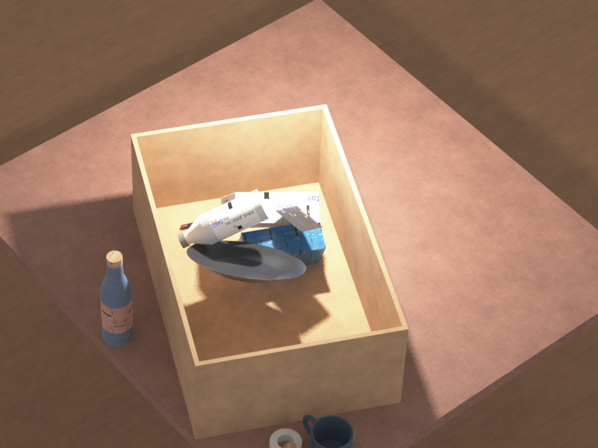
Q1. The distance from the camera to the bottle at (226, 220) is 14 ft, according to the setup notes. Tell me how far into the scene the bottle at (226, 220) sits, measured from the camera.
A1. 14 ft.

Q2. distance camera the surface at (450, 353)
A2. About 14.2 ft.

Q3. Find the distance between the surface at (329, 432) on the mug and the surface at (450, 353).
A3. About 1.1 ft.

